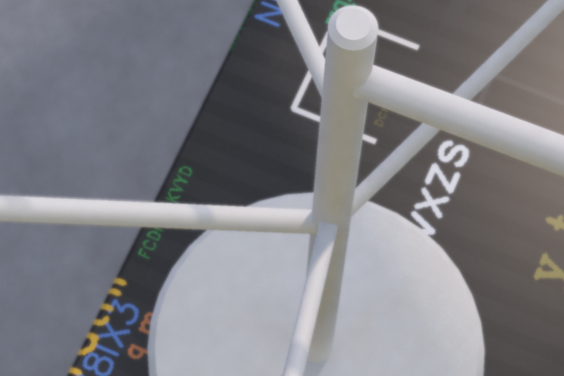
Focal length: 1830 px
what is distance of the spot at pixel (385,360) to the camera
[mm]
725 millimeters

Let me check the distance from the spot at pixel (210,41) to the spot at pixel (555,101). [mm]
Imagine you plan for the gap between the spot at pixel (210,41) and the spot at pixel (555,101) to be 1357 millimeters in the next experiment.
914 millimeters

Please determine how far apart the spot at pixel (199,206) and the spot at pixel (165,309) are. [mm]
160 millimeters

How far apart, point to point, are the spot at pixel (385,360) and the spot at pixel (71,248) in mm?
901 millimeters

